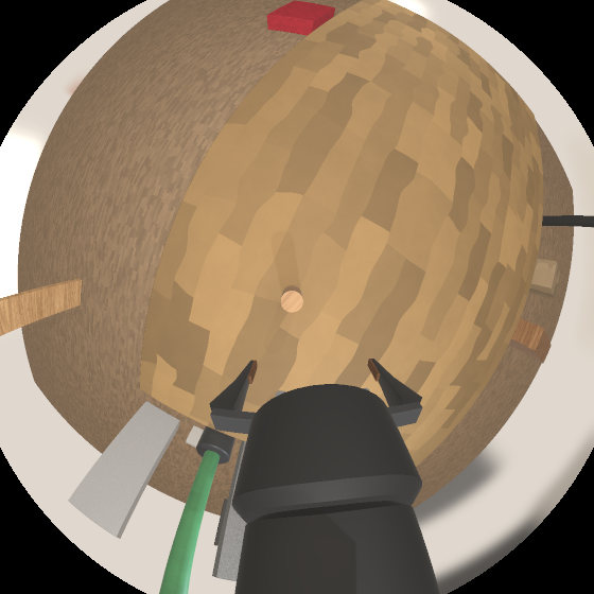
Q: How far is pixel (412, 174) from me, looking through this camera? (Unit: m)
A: Looks like 0.28 meters.
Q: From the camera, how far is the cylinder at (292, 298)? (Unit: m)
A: Roughly 0.27 meters.
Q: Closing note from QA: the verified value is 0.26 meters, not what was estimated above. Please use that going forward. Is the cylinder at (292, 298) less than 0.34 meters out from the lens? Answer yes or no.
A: Yes.
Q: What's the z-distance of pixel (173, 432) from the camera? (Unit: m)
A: The camera is 1.27 meters from pixel (173, 432).
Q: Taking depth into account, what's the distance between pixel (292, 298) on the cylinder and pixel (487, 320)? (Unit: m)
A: 0.45 meters
